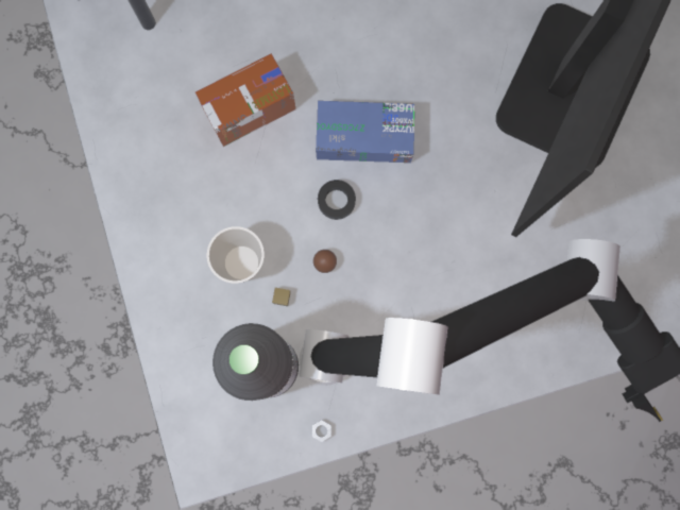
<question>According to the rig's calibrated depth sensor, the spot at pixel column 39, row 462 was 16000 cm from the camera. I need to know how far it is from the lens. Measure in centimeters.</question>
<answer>About 195.9 cm, going by the photo. Is 16000 cm a typo?</answer>
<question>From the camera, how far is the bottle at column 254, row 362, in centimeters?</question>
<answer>89.7 cm</answer>
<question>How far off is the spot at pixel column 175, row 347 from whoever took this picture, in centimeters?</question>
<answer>120.9 cm</answer>
